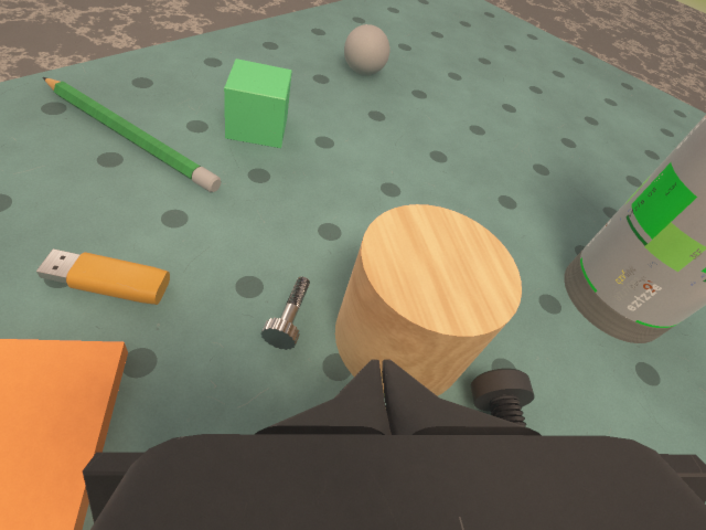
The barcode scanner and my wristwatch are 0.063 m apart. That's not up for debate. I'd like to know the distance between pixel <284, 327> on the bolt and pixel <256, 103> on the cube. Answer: Approximately 0.132 m
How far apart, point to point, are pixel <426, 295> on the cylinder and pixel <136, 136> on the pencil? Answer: Approximately 0.178 m
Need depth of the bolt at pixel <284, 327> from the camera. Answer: Approximately 0.169 m
